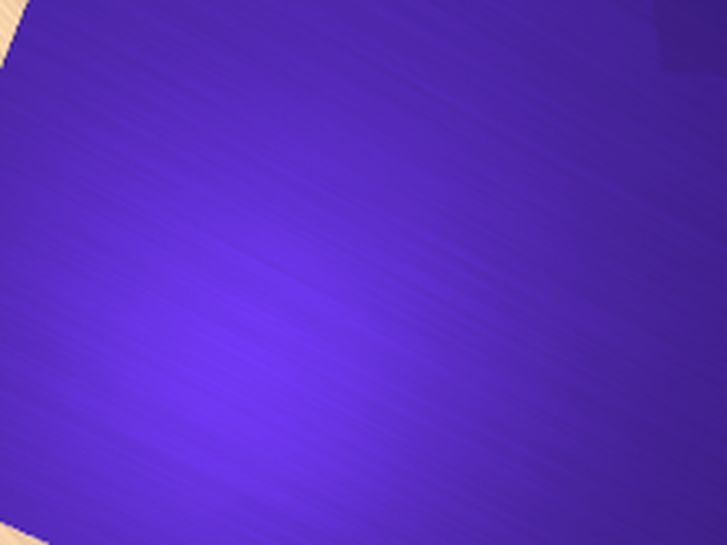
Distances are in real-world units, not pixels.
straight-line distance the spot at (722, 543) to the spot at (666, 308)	6 cm.
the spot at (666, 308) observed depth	21 cm.
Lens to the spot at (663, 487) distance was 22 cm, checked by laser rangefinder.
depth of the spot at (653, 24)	19 cm.
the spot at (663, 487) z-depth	22 cm.
